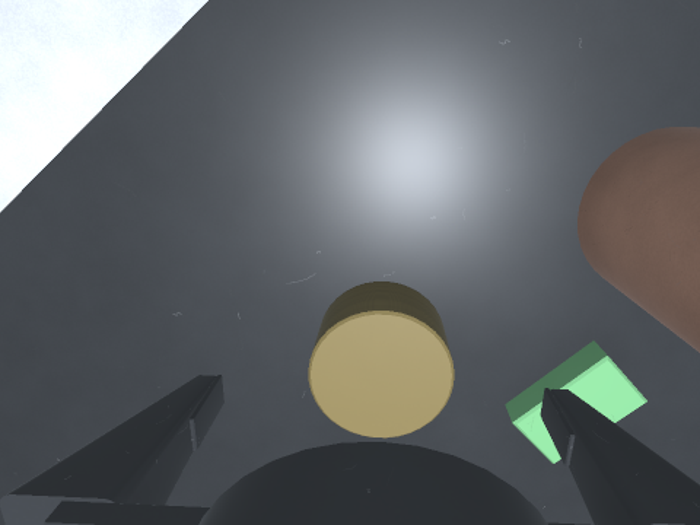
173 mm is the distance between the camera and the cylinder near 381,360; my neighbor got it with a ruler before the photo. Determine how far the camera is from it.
173 mm.
